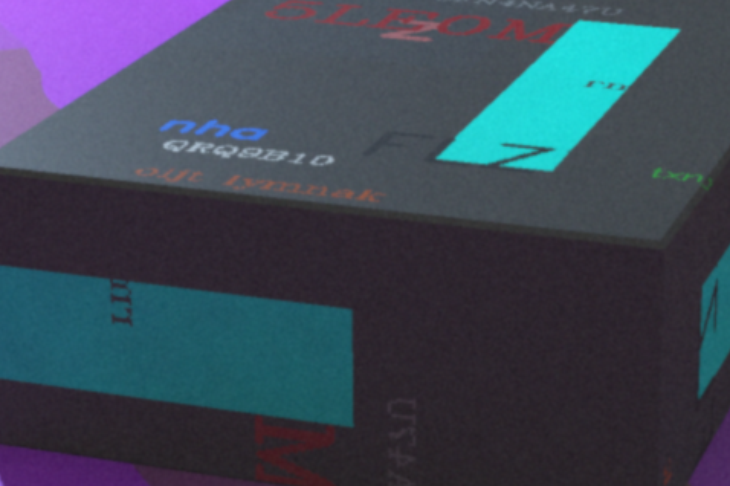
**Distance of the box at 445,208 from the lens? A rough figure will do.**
34 cm

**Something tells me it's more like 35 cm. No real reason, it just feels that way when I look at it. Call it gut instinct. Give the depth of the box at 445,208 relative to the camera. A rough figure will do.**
34 cm

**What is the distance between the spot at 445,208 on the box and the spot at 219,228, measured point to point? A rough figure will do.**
3 cm

